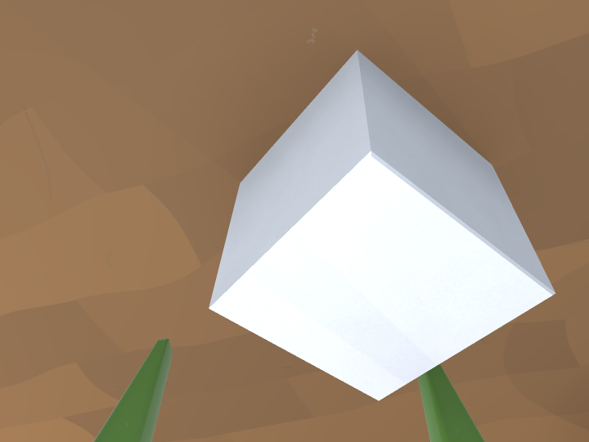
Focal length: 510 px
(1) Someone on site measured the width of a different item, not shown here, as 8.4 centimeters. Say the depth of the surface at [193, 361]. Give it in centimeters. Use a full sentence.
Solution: The camera is separated from the surface at [193, 361] by 23.6 centimeters.
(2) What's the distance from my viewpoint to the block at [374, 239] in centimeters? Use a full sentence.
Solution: The z-distance from the camera to the block at [374, 239] is 11.1 centimeters.
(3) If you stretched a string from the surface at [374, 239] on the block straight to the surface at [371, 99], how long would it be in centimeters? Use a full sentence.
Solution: In the real scene, the surface at [374, 239] on the block and the surface at [371, 99] are separated by 3.5 centimeters, point to point.
